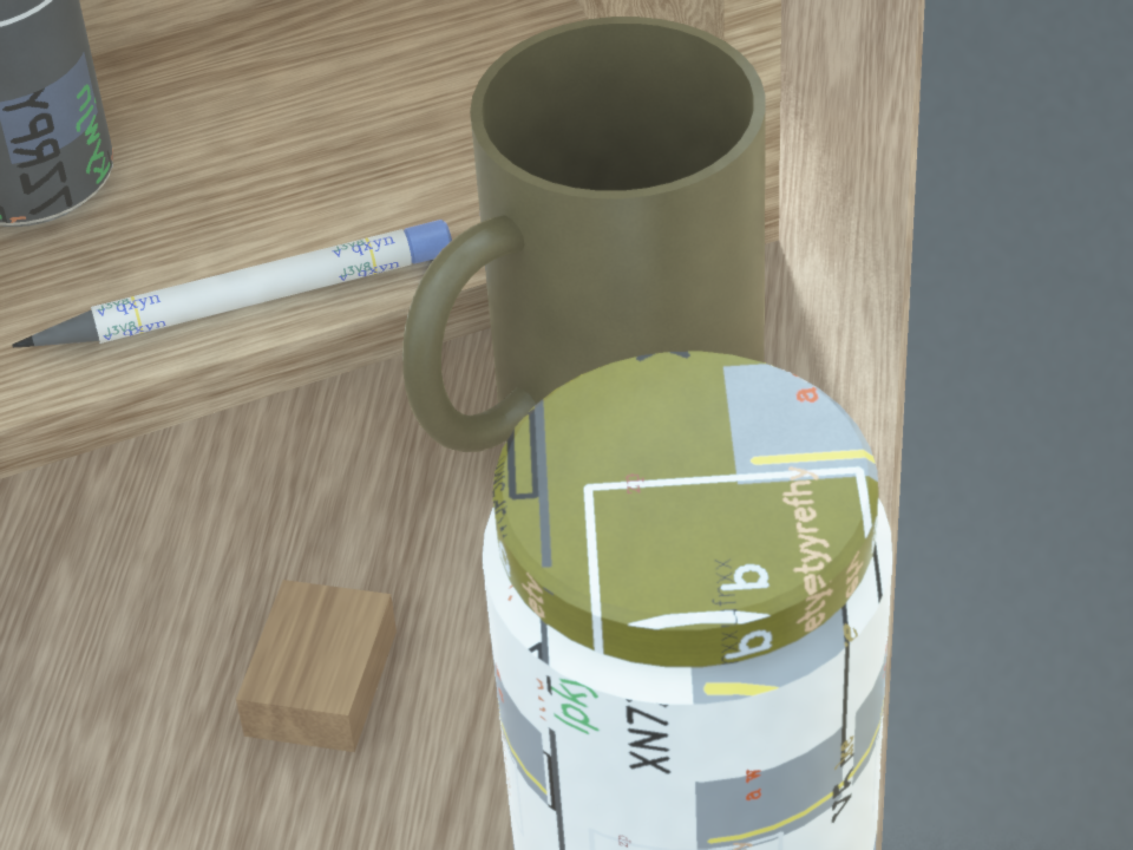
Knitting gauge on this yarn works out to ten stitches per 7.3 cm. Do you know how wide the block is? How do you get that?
Distance from the camera ≈ 64.5 cm
Edge pixels: (257, 644), (376, 685)
Size in the image = sqrt((376 - 257)^2 + (685 - 644)^2) = 126 px
Focal length ≈ 2560 px
Physical size = distance from the camera * size in the image / focal length = 64.5 * 126 / 2560 = 3.2 cm
